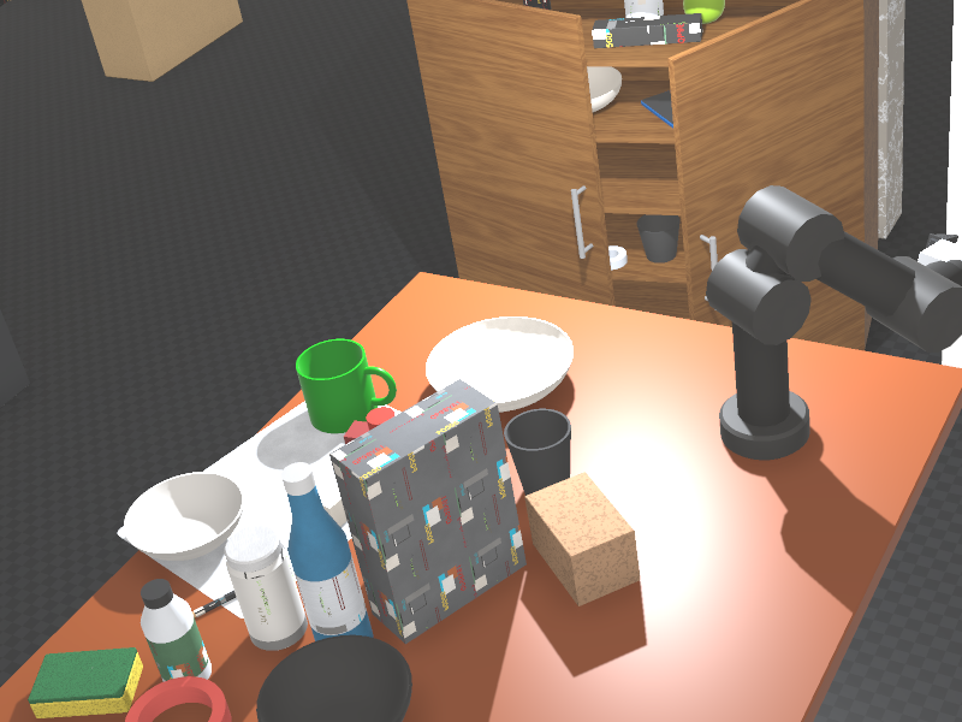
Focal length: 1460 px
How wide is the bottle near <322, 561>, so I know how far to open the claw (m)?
About 0.06 m

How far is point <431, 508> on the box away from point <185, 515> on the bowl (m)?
About 0.41 m

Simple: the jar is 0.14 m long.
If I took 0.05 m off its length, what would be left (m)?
0.09 m

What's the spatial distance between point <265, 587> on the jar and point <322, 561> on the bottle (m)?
About 0.09 m

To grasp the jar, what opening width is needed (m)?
About 0.06 m

